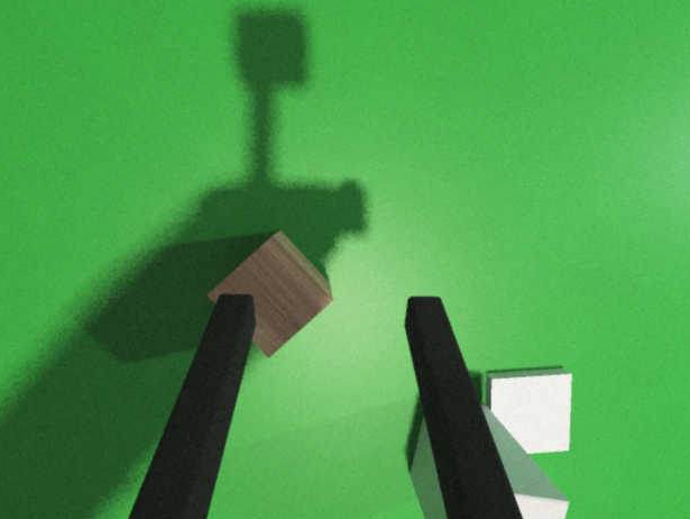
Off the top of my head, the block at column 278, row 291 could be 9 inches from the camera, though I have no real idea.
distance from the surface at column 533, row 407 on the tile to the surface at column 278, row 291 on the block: 7.5 inches
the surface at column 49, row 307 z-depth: 10 inches
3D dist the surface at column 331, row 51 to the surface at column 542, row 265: 7.6 inches
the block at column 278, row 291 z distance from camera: 8.5 inches
